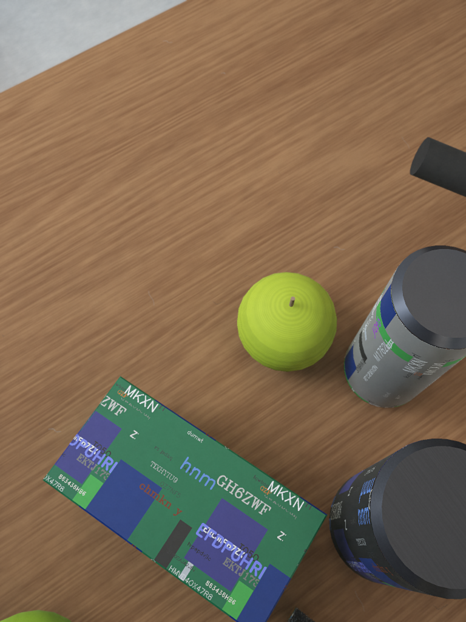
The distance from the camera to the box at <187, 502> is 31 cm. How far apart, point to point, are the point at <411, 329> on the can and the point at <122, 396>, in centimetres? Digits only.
15.4
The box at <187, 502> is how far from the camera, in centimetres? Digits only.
31
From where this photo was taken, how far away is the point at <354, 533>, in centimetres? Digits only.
30
